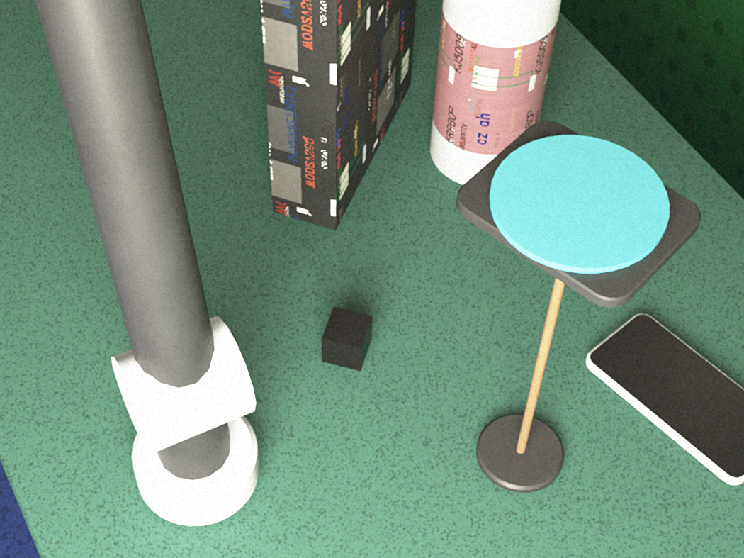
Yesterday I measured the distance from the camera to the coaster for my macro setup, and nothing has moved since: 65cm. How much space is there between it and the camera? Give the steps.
Depth = 65.0 cm (your figure)
There's nothing to calculate: the depth is 65.0 cm.
